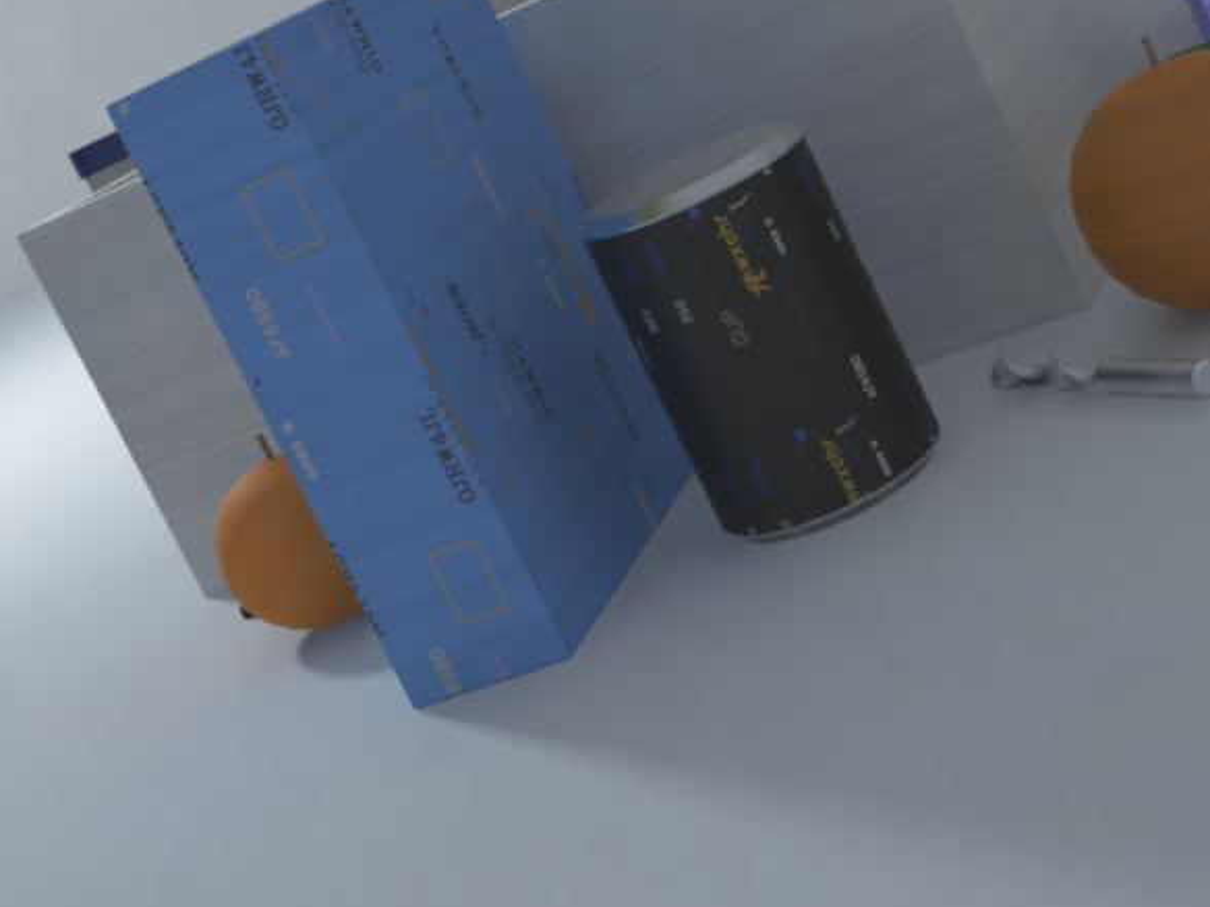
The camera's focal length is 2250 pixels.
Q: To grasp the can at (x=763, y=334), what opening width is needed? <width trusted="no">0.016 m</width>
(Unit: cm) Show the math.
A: Distance ≈ 67.2 cm
Opposite edges: (656, 388), (873, 286)
Span in pixels = √((873 − 656)² + (388 − 286)²) = 240 px
Real span = distance × span in pixels / focal length = 67.2 × 240 / 2250 = 7.2 cm
